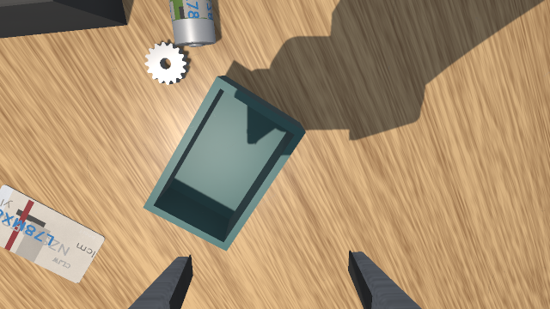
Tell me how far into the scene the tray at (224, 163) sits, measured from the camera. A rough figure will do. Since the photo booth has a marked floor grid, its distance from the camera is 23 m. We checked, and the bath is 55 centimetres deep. About 23 centimetres, going by the photo. Is 23 m a typo?
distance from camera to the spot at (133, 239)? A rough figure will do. Approximately 25 centimetres
